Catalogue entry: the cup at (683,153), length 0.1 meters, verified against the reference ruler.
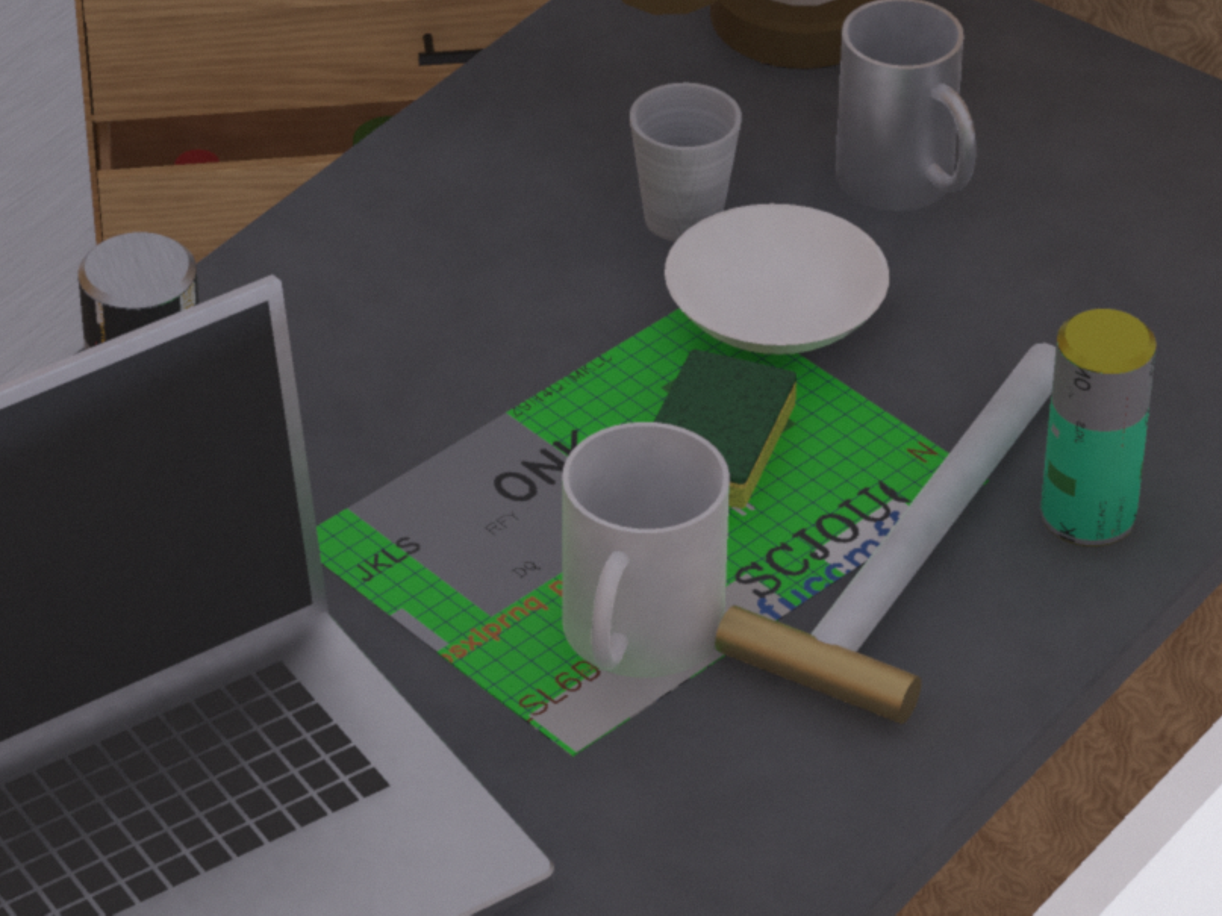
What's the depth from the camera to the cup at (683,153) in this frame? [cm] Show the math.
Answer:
True size ≈ 10.0 cm (your figure)
Opposite edges: (680, 83), (700, 220)
Size in pixels = √((700 − 680)² + (220 − 83)²) = 138 px
Focal length ≈ 4390 px
Depth = focal length × true size ÷ size in pixels = 4390 × 10.0 ÷ 138 = 318.1 cm
